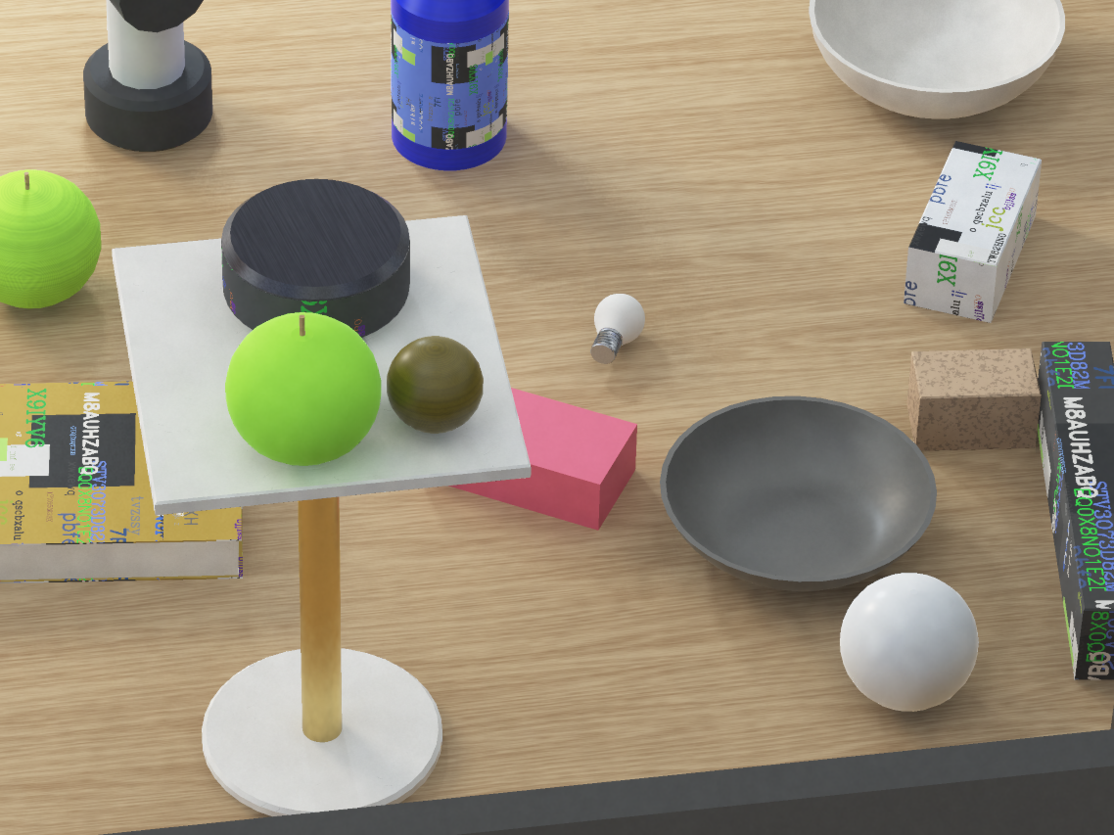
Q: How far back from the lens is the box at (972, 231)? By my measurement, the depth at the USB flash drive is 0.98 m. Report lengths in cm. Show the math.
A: Physical size: about 5.6 cm
Edge pixels: (924, 211), (1020, 251)
Apparent size = sqrt((1020 - 924)^2 + (251 - 211)^2) = 104 px
Focal length: about 4940 px
Distance = focal length * physical size / apparent size = 4940 * 5.6 / 104 = 266.0 cm
